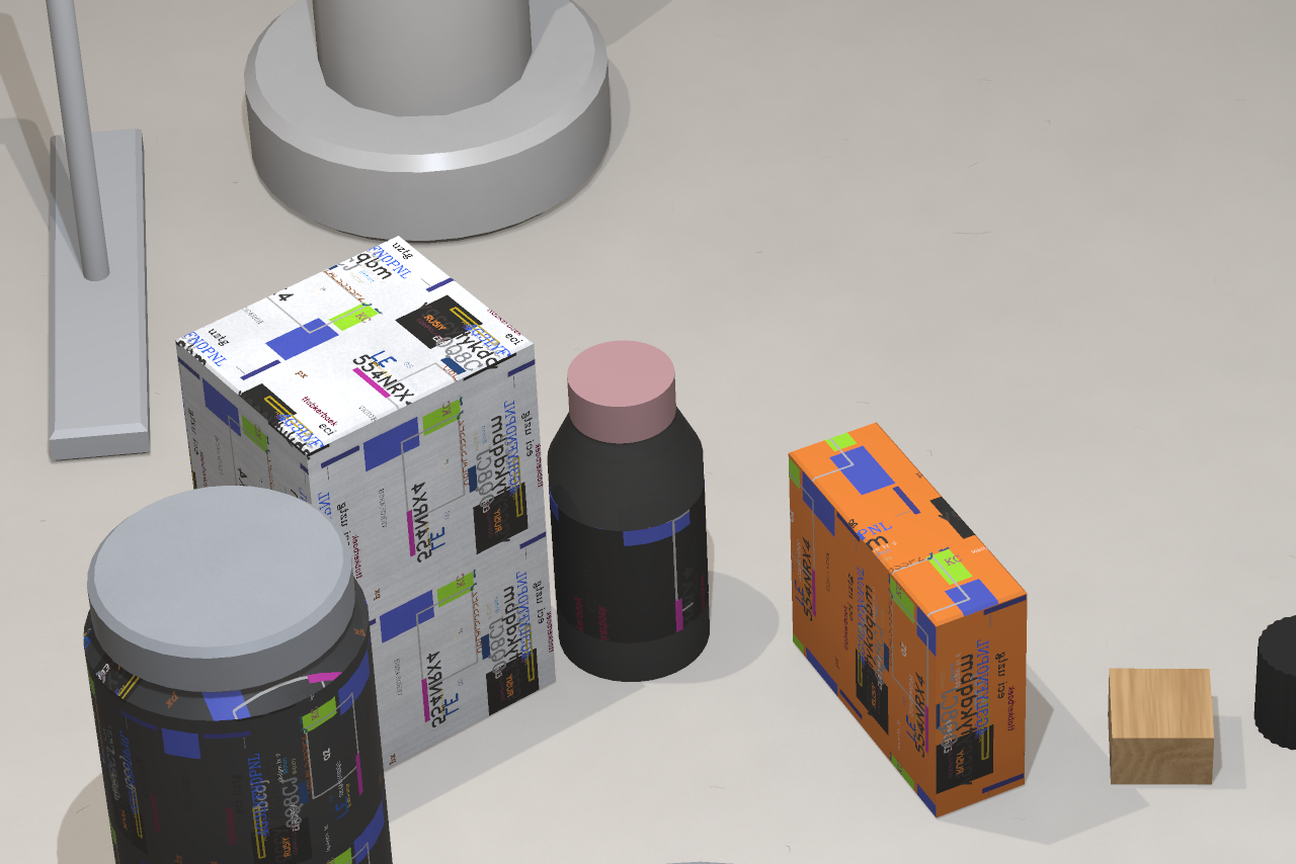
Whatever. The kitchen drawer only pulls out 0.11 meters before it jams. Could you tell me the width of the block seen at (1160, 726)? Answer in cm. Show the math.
Distance from the camera ≈ 135.3 cm
Endpoints: (1109, 726), (1212, 726)
Span in pixels = 1212 - 1109 = 103 px
Focal length ≈ 4890 px
Physical span = distance from the camera · span in pixels / focal length = 135.3 · 103 / 4890 = 2.8 cm
